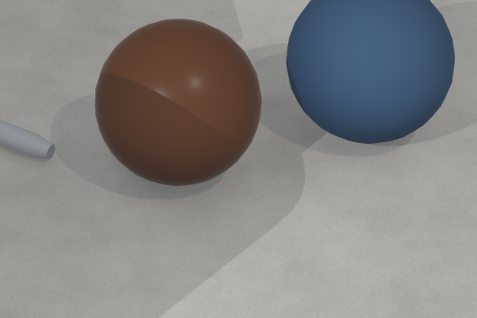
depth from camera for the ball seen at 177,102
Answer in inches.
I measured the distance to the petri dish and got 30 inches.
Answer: 27.6 inches
